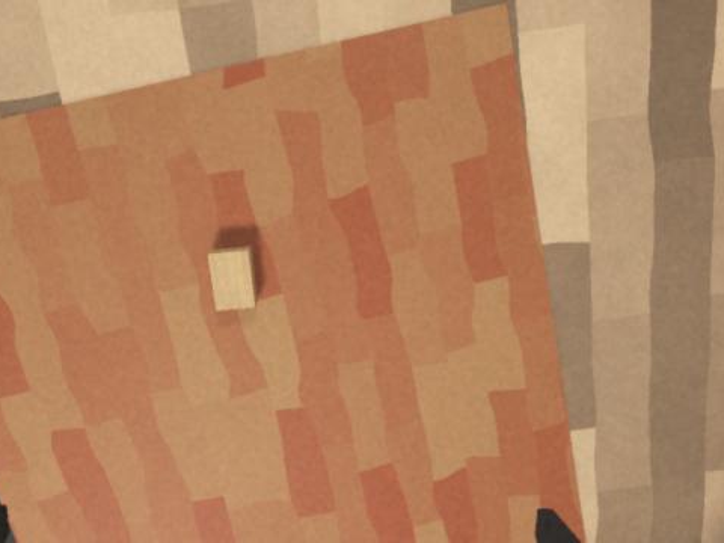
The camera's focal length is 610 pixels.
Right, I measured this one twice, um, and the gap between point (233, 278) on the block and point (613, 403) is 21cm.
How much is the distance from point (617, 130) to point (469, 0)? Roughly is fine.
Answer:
9cm
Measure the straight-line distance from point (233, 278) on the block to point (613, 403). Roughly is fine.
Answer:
21cm, as you mentioned.
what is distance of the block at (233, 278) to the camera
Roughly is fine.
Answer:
It's 29cm away.
